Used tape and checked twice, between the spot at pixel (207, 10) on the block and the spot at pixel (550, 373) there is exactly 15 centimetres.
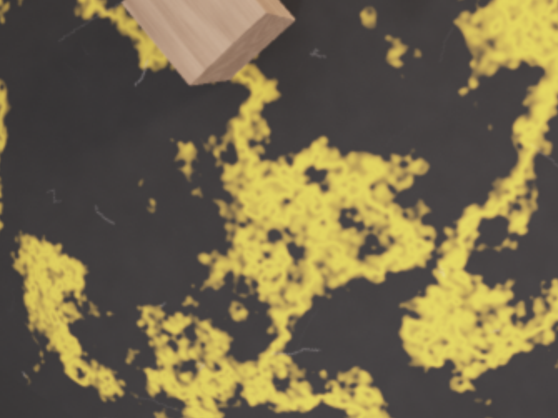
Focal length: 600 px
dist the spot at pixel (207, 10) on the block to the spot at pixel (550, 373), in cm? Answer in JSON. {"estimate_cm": 15}
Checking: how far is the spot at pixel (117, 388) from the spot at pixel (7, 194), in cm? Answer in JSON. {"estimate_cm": 8.2}
